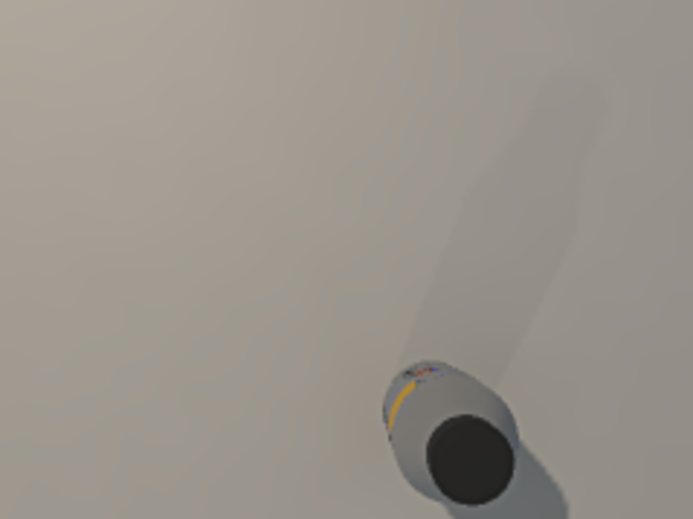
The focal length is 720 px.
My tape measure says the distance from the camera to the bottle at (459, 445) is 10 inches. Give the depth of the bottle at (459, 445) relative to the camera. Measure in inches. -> 10 inches.
